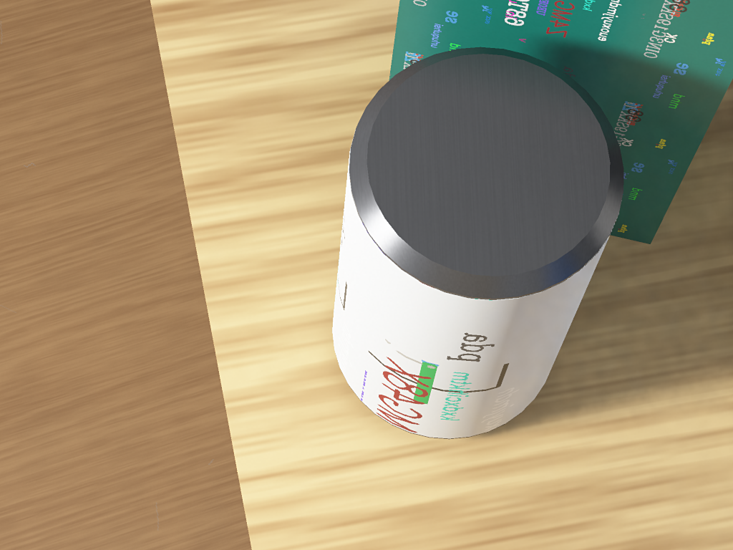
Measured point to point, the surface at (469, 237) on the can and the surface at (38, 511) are 0.834 meters apart.
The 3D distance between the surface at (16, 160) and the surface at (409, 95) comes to 0.897 meters.
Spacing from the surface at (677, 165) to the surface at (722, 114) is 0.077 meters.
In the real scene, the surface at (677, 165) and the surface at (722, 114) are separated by 0.077 meters, point to point.
